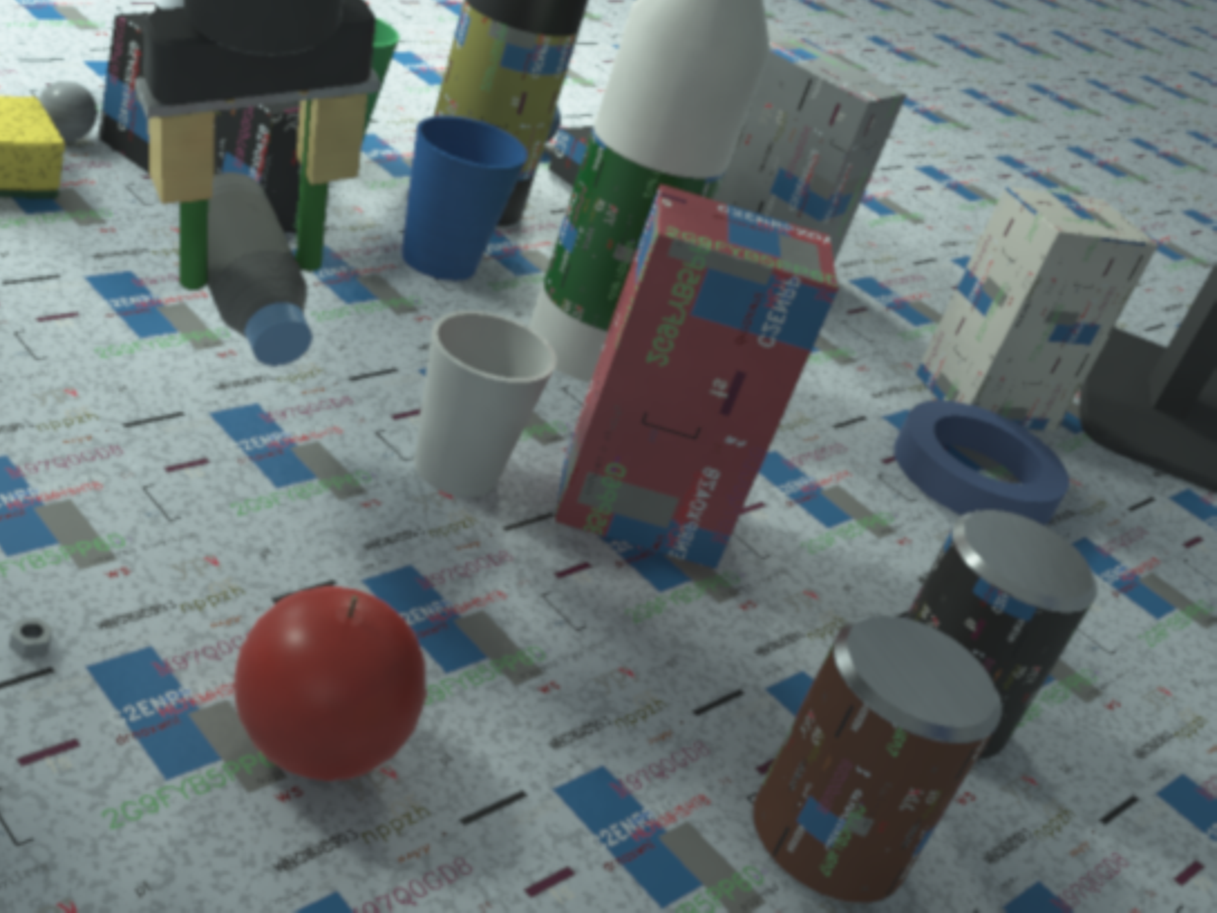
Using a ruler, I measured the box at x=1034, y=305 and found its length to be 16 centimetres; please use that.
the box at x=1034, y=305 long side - 16 centimetres.
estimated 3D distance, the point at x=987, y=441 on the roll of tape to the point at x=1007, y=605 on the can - 34 centimetres.
